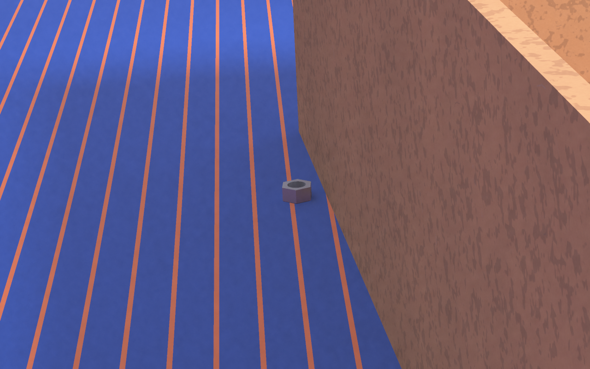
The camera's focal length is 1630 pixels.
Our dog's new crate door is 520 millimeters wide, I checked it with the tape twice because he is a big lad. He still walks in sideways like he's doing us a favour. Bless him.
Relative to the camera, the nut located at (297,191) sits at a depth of 551 millimeters.
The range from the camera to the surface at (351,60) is 474 millimeters.
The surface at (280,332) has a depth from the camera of 458 millimeters.
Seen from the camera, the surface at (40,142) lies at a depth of 628 millimeters.
